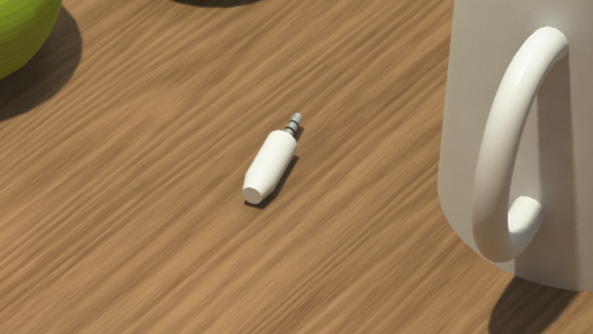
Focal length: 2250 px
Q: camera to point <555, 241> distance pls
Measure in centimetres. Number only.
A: 65.6
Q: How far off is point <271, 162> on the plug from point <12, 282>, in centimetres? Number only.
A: 8.9
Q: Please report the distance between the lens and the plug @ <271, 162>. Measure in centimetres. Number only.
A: 69.2
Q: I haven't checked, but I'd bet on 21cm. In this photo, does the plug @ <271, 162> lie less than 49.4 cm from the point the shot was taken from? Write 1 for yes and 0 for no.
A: 0
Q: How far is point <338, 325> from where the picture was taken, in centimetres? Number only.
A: 65.4
